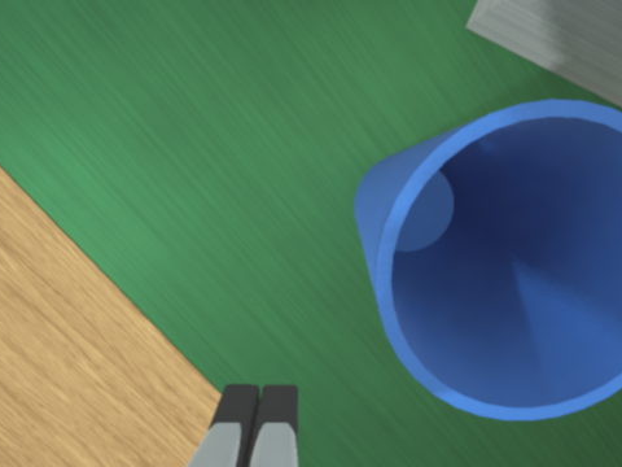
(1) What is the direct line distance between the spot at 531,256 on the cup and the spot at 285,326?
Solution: Roughly 4.3 in
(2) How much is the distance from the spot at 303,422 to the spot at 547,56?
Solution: Roughly 7.6 in
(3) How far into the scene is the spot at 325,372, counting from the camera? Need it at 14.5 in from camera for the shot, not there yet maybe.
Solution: Roughly 7.7 in
